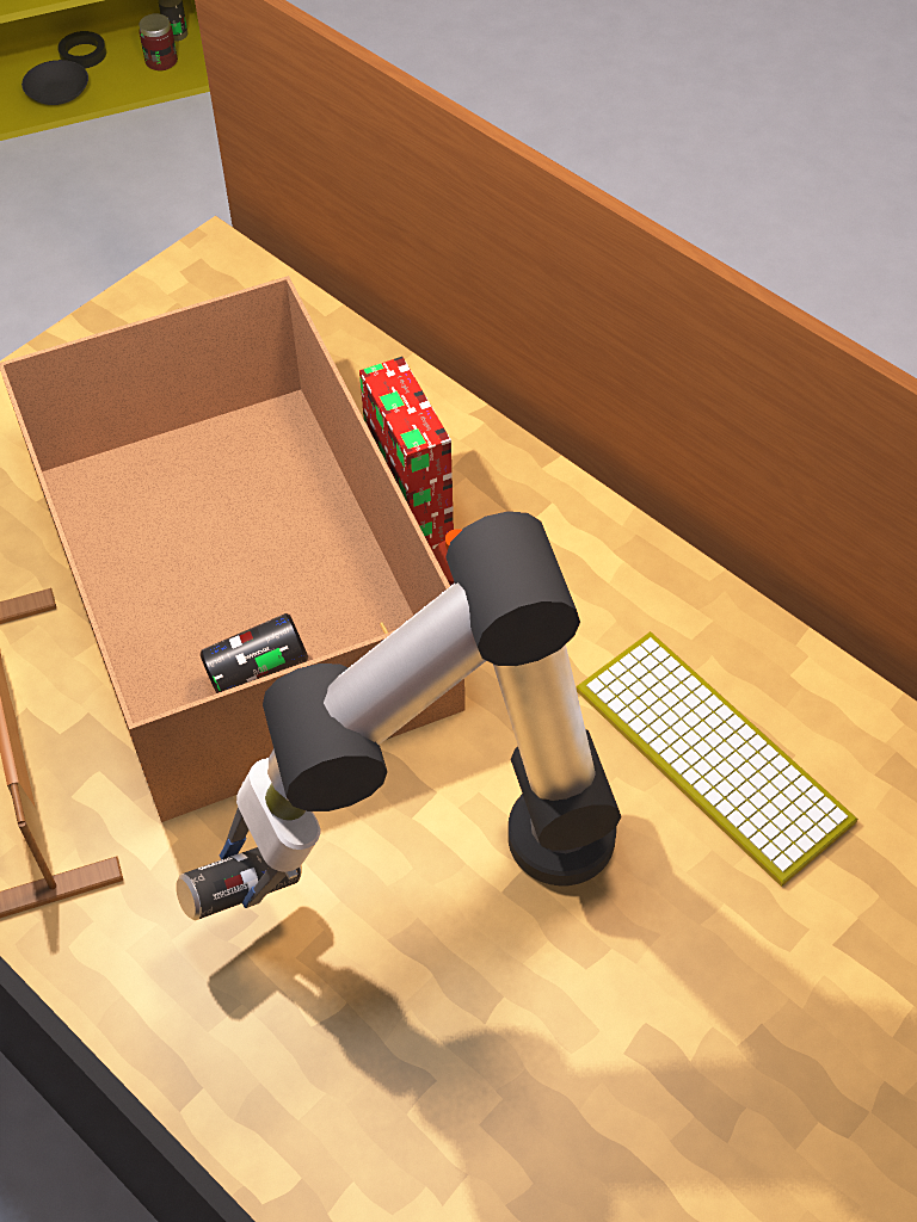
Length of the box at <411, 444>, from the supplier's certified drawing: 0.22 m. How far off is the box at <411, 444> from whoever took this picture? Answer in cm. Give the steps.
Real span ≈ 22.0 cm (given)
Opposite edges: (374, 365), (453, 518)
Span in pixels = √((453 − 374)² + (518 − 365)²) = 172 px
Focal length ≈ 1660 px
Distance = focal length × real span / span in pixels = 1660 × 22.0 / 172 = 212.3 cm
